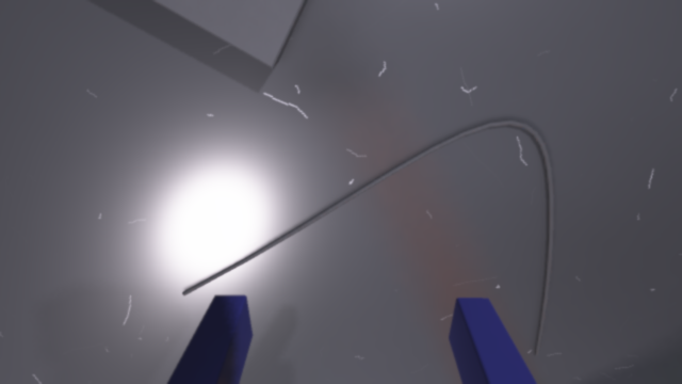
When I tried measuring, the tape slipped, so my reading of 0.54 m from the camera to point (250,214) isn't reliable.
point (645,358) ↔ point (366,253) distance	0.258 m
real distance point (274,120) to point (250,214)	0.062 m
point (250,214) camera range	0.223 m
